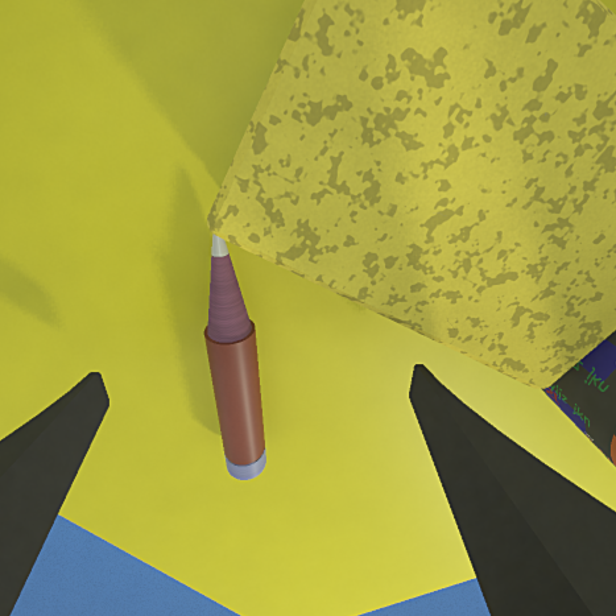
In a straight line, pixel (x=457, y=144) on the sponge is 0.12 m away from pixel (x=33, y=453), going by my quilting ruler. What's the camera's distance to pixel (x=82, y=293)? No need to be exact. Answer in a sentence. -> It's 0.11 m away.
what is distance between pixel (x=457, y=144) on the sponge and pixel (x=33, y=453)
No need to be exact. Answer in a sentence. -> It comes to 0.12 m.
